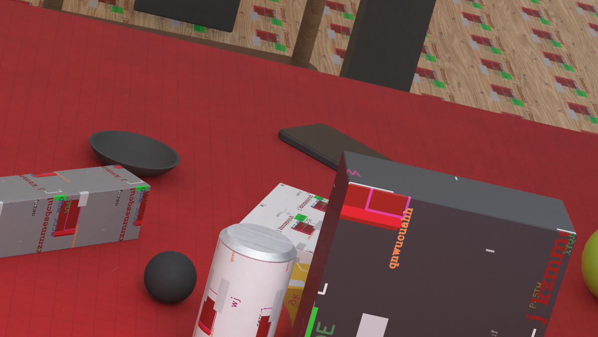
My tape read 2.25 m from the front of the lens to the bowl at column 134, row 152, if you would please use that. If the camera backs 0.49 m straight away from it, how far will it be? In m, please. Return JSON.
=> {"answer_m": 2.74}
